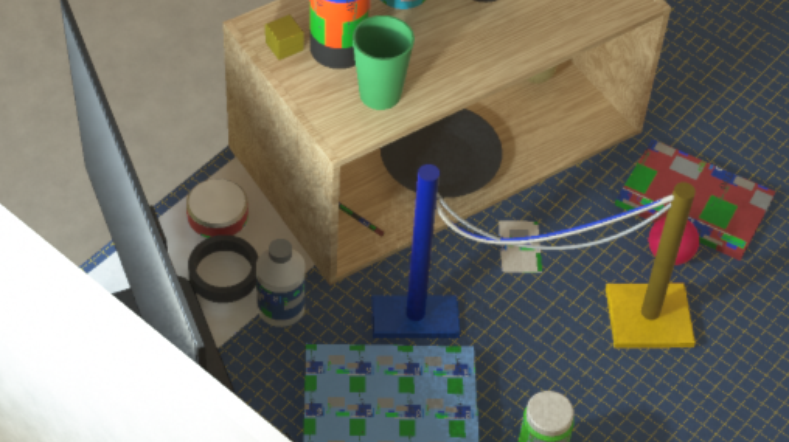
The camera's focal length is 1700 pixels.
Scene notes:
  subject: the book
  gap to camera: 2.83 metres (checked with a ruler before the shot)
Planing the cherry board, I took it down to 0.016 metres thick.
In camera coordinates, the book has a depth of 2.83 metres.
